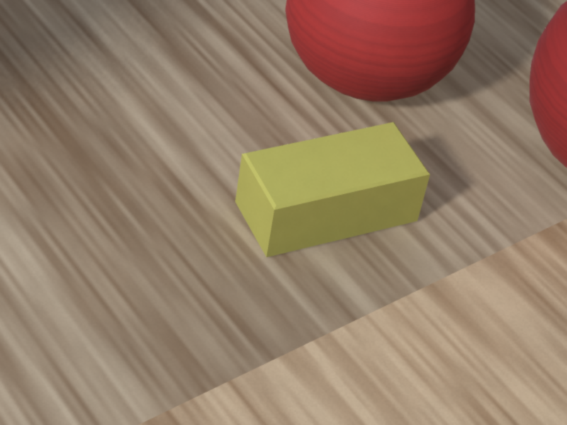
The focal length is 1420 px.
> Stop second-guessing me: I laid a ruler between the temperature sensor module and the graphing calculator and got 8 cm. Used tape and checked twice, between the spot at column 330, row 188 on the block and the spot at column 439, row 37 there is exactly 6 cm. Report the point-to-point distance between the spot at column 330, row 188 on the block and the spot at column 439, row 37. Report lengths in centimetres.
6 cm
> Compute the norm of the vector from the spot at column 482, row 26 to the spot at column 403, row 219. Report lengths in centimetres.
10 cm
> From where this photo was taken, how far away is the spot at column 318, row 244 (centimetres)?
38 cm
